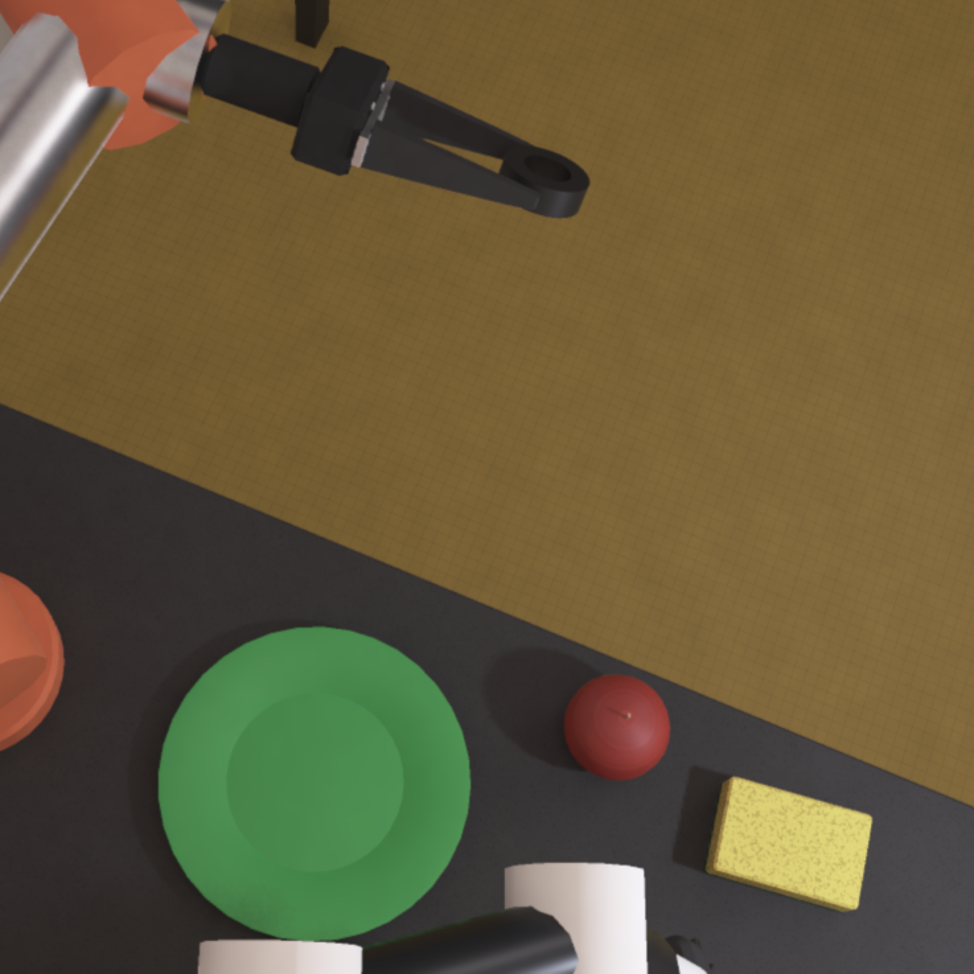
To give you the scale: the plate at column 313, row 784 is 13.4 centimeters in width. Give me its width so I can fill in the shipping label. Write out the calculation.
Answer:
Actual size = 13.4 cm, as given
So the width is 13.4 cm.
